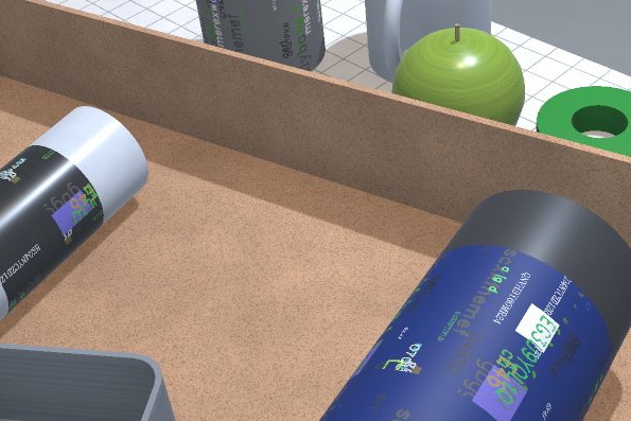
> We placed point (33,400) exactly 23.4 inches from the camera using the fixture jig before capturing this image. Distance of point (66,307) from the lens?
Approximately 26.9 inches.
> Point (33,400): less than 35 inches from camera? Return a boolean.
True
